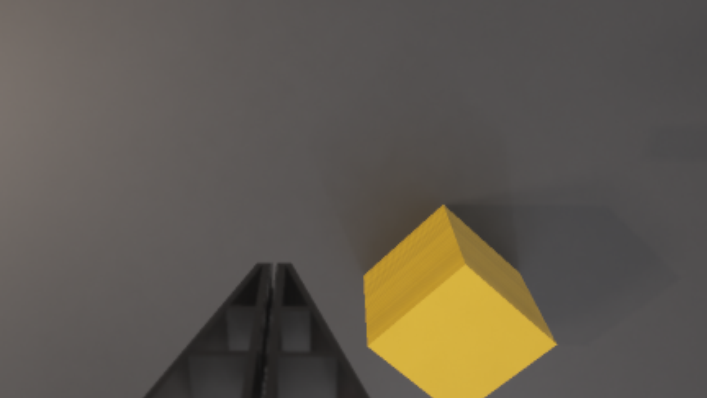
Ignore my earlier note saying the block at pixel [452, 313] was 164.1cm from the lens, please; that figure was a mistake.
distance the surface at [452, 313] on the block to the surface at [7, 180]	20.2cm.
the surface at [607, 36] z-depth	23cm.
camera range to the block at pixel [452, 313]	22.2cm.
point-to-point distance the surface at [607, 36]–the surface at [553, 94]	2.9cm.
